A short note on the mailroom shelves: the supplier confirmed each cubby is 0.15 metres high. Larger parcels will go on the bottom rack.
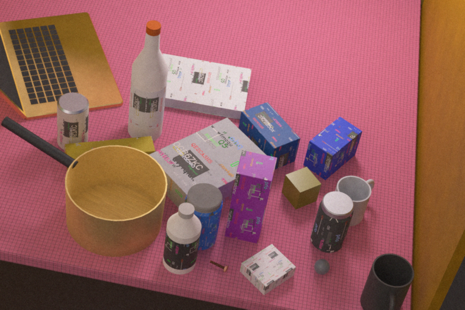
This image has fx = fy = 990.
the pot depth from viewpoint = 2.1 metres
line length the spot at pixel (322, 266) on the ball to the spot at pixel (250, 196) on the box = 0.2 metres
